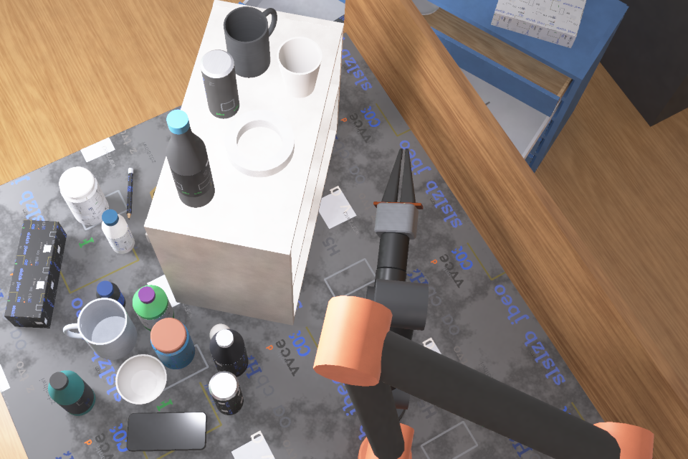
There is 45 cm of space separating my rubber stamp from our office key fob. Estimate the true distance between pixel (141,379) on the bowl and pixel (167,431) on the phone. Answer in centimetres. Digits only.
12

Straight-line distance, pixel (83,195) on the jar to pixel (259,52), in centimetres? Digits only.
48

